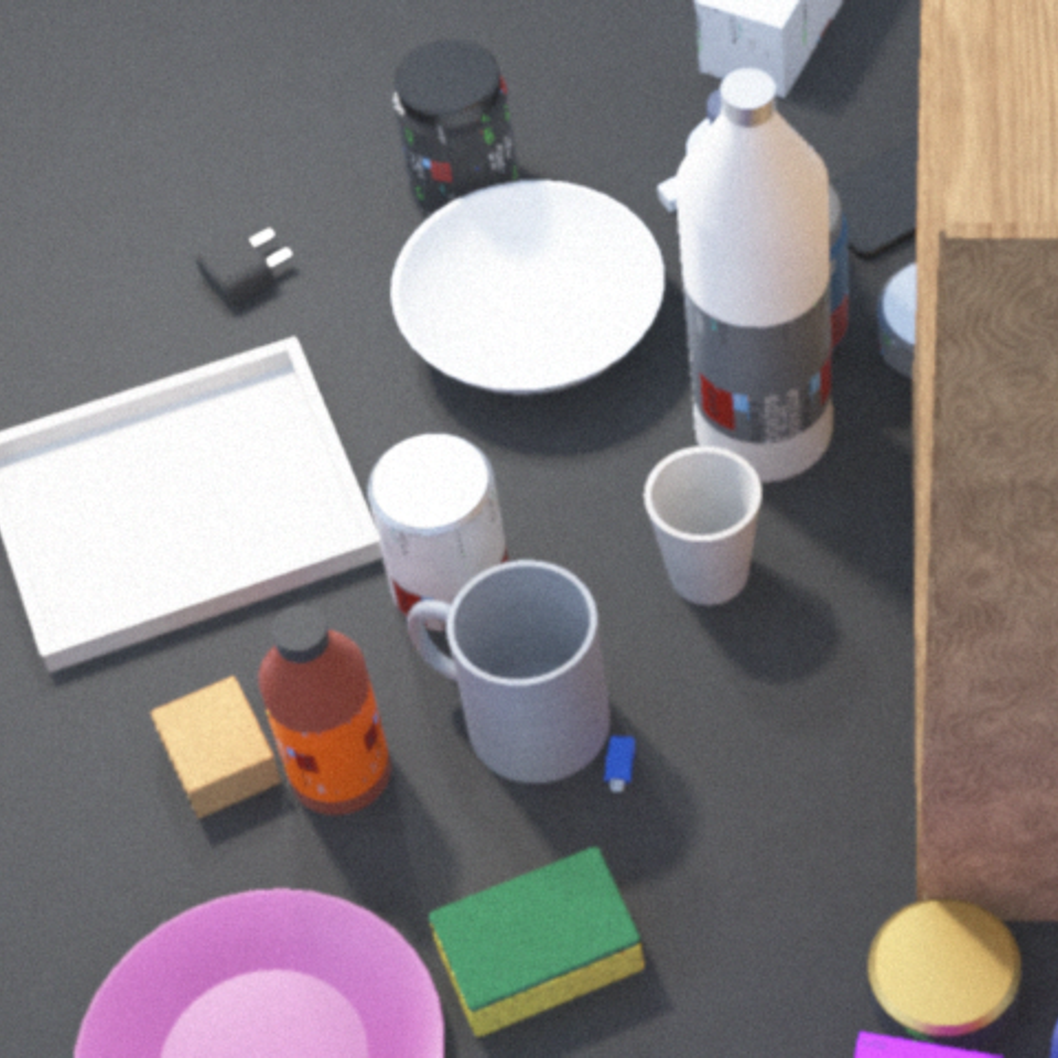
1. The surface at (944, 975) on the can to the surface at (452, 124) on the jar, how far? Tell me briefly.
Estimated: 0.66 m.
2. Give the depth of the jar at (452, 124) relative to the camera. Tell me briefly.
Looks like 1.89 m.
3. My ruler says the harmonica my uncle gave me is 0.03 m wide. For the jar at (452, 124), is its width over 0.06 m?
Yes
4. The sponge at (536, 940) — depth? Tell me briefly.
1.61 m, roughly.
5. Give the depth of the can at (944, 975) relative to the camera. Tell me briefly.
1.6 m or so.
